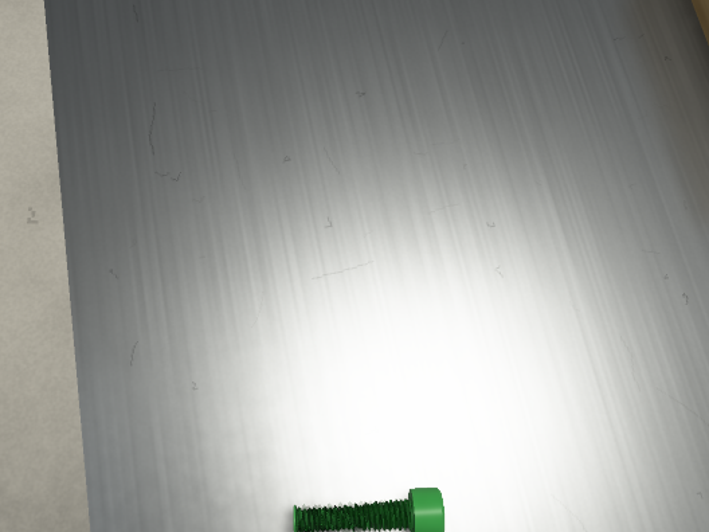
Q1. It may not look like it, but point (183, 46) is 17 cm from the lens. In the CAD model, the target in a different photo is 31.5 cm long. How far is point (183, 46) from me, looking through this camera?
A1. Based on your figure, 17 cm.

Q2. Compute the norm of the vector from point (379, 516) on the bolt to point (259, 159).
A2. Straight line: 8.3 cm.

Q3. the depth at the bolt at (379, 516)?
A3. 13 cm.

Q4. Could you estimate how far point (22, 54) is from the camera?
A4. That's 16.7 cm.

